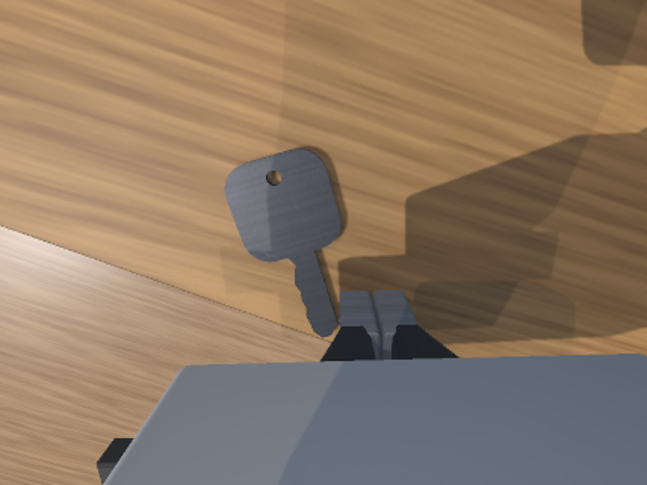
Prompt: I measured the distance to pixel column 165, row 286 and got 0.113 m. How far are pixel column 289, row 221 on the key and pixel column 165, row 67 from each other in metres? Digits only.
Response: 0.048

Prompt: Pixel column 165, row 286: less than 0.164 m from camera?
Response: Yes.

